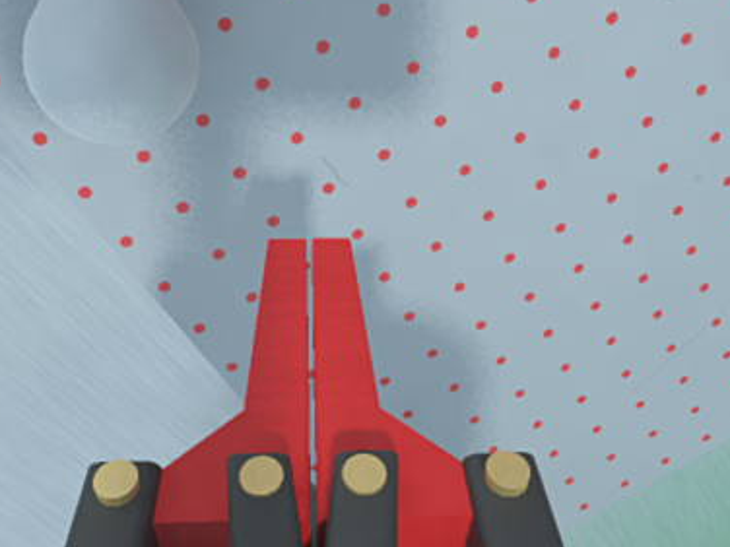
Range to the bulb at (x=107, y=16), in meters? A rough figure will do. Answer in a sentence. It's 0.14 m away.
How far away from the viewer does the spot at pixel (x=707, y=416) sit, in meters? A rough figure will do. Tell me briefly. Roughly 0.29 m.
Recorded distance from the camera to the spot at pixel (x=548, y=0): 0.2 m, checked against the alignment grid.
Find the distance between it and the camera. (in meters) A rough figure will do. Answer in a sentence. It's 0.2 m.
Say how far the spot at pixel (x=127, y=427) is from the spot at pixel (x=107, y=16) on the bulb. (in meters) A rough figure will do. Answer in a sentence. It comes to 0.14 m.
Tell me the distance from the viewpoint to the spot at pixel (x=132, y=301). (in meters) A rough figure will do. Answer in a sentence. The camera is 0.22 m from the spot at pixel (x=132, y=301).
